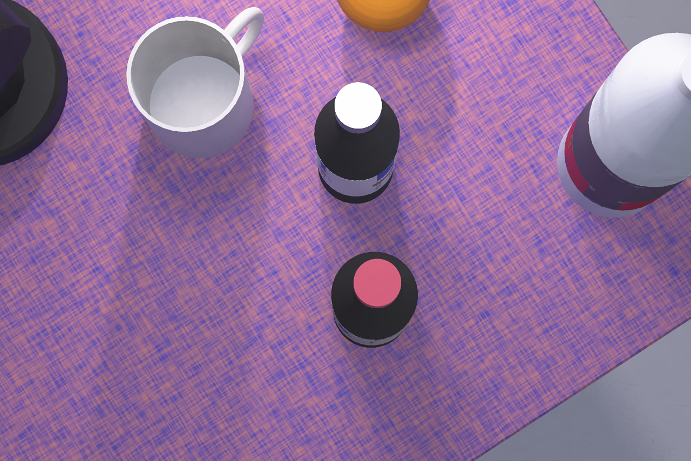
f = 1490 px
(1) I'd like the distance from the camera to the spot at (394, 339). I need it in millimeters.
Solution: Around 1155mm.
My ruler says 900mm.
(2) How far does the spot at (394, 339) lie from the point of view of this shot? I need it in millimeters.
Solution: 900mm from the camera.
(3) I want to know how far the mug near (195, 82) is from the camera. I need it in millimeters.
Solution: The depth is 924mm.
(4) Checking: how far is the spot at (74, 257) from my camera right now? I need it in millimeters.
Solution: The camera is 913mm from the spot at (74, 257).
